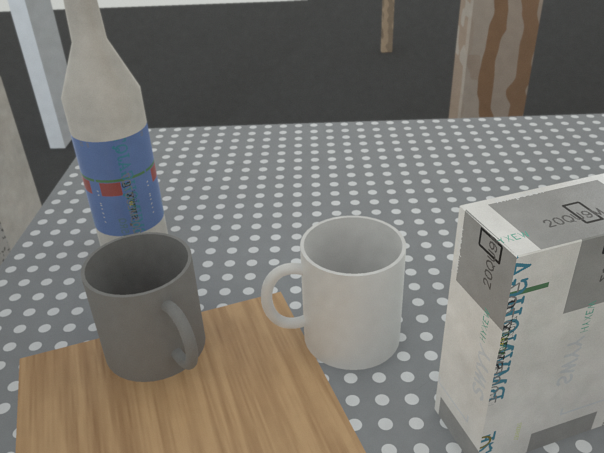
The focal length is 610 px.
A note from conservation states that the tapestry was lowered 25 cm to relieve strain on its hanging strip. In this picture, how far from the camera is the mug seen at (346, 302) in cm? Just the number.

48.7

